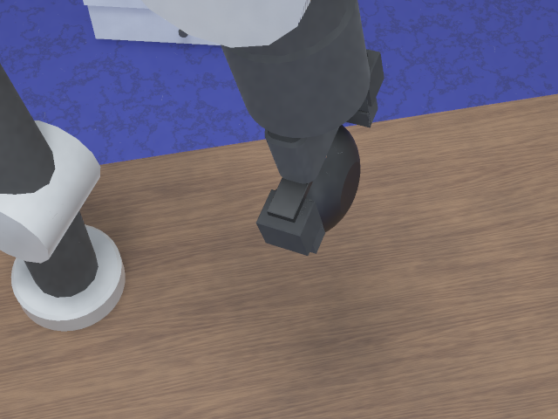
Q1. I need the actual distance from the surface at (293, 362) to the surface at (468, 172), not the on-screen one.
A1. Just about 325 mm.

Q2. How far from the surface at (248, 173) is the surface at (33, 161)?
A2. Around 347 mm.

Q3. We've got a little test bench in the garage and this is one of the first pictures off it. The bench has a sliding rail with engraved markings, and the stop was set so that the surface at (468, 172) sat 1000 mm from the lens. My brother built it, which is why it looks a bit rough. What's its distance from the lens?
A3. The depth is 1000 mm.

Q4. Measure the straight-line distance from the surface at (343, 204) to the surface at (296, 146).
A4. Straight line: 113 mm.

